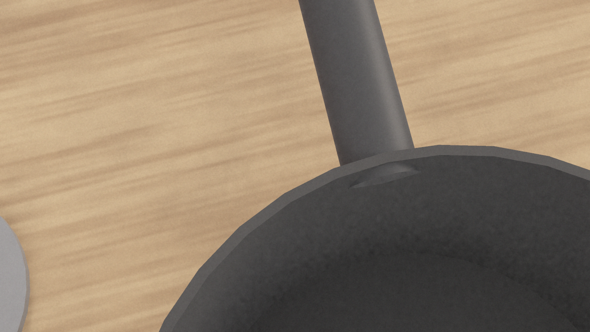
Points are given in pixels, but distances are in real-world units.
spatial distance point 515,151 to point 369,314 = 10 cm
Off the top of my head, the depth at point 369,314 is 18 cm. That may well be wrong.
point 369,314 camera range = 25.7 cm
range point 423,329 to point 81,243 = 13.8 cm
